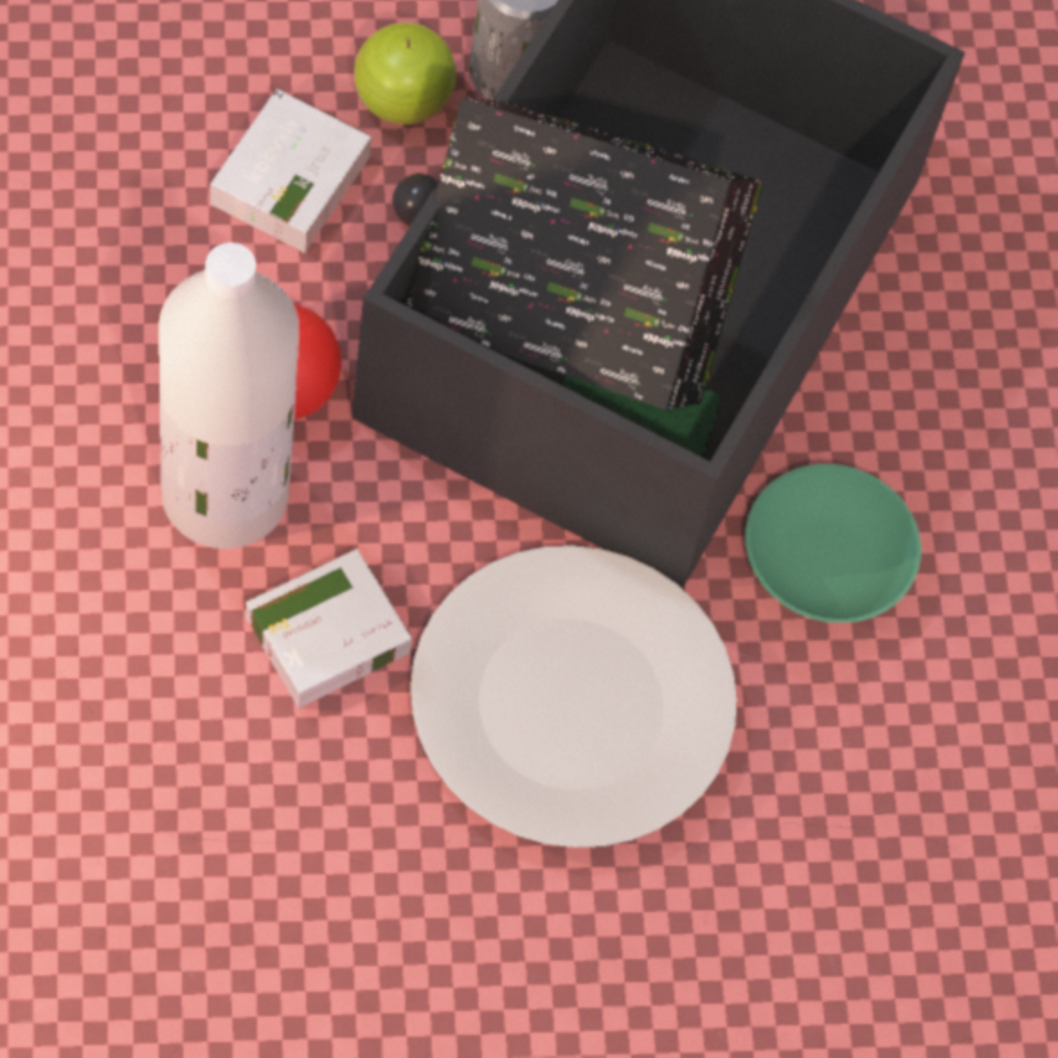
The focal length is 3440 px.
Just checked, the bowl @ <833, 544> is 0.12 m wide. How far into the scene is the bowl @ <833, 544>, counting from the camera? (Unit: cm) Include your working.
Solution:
Real size = 12.0 cm (given)
Edge pixels: (747, 543), (920, 543)
Apparent size = 920 − 747 = 173 px
Distance = focal length × real size ÷ apparent size = 3440 × 12.0 ÷ 173 = 238.6 cm
